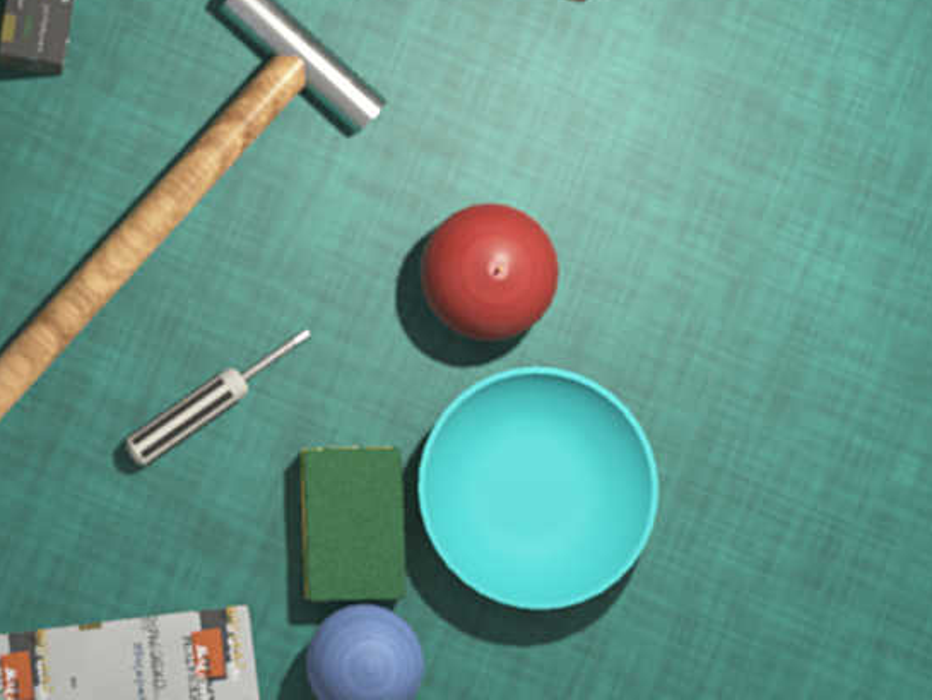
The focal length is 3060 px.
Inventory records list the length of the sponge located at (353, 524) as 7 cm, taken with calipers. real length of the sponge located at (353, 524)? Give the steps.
Physical size = 7.0 cm (as stated)
Answer: 7.0 cm
